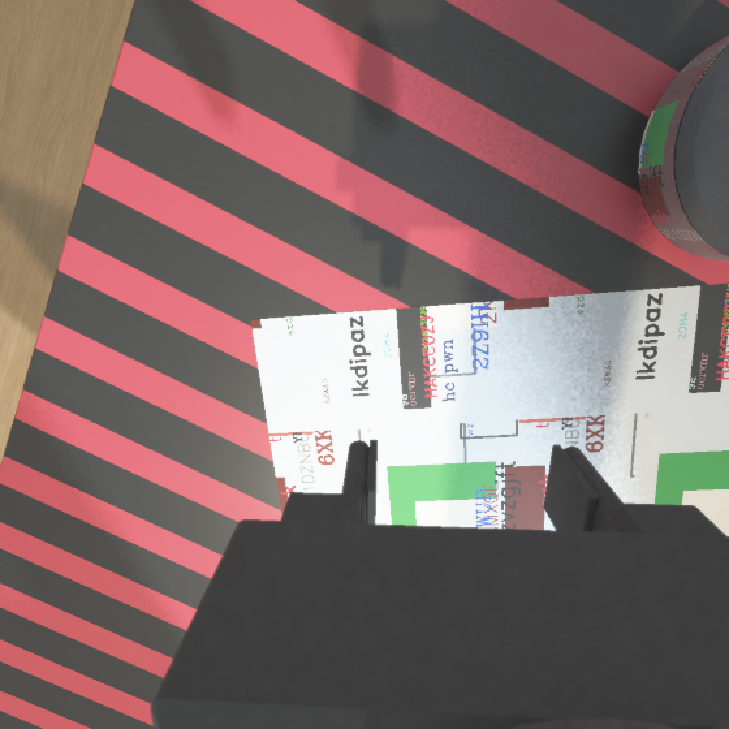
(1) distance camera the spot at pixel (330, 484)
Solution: 247 mm
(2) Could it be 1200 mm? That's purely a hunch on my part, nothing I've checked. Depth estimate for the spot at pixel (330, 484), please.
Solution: 247 mm
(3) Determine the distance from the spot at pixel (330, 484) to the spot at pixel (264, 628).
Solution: 184 mm
